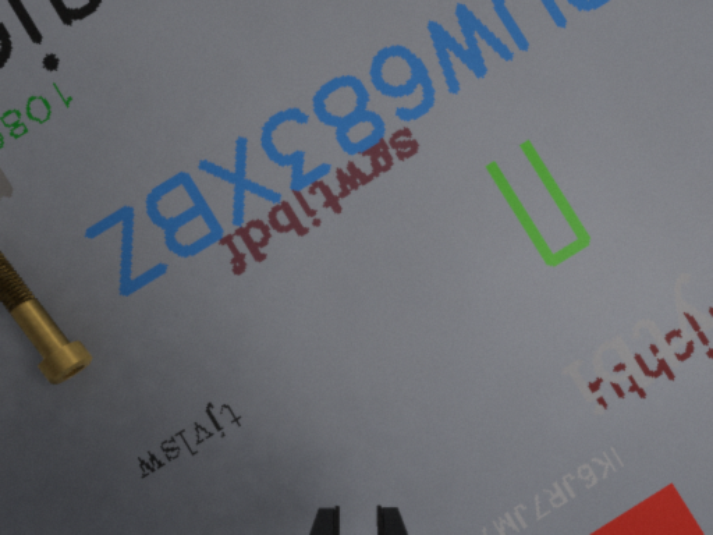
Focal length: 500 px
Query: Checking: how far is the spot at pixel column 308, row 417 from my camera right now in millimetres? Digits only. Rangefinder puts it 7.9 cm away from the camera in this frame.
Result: 79
